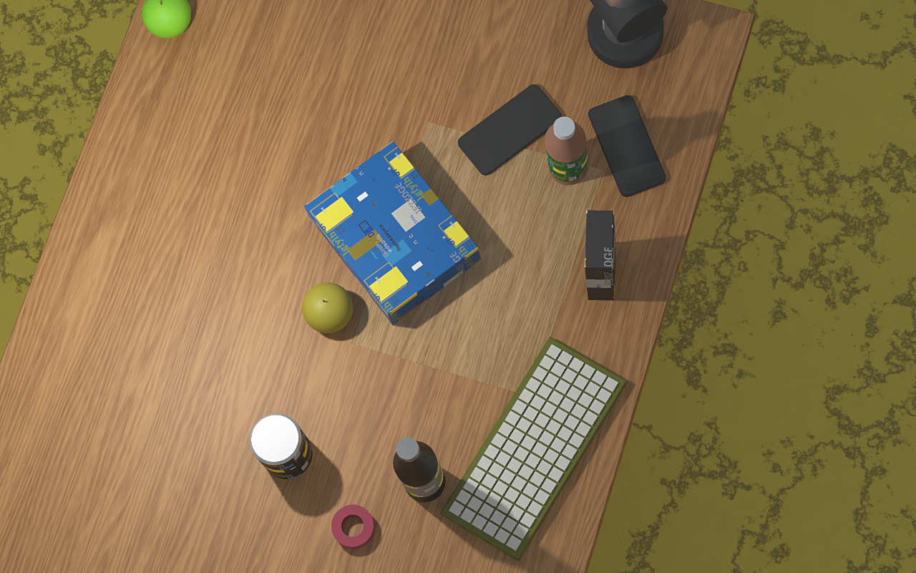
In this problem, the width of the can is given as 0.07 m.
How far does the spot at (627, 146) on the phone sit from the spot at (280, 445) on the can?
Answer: Roughly 0.66 m.
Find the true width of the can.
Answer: 0.07 m.
